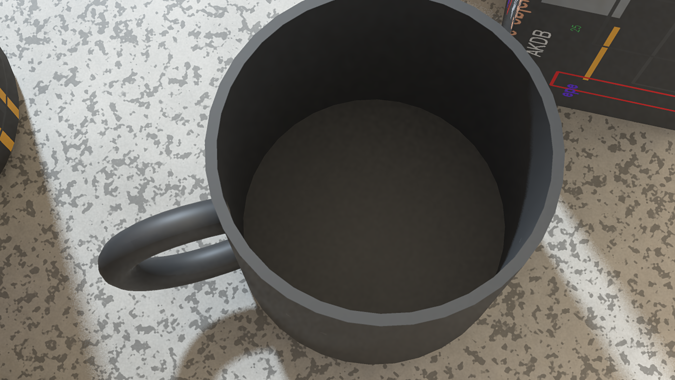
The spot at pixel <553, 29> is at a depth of 303 millimeters.
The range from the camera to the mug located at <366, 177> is 346 millimeters.
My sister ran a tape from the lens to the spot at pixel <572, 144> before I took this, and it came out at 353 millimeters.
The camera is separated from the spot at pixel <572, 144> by 353 millimeters.
